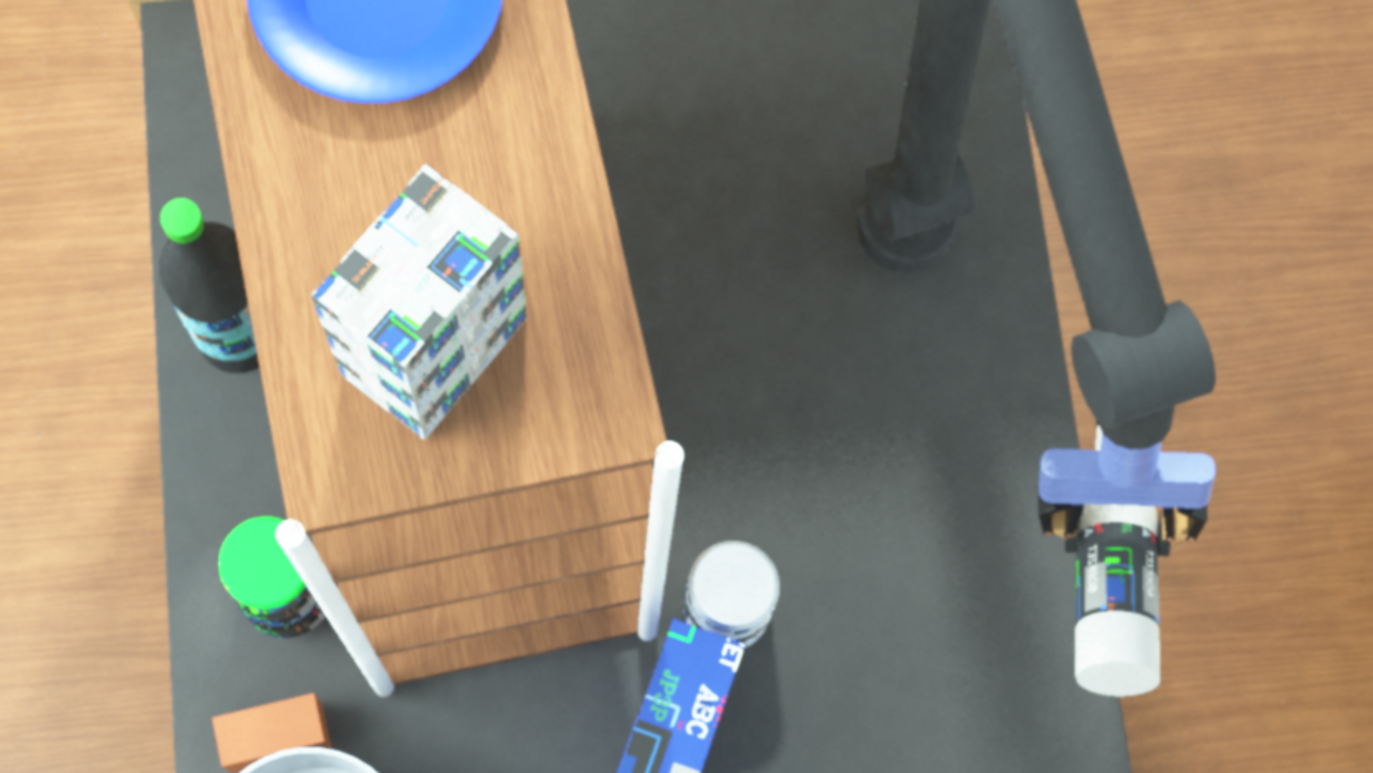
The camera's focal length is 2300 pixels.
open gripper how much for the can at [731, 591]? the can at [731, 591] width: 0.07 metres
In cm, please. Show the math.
Actual size = 7.0 cm (as stated)
Answer: 7.0 cm
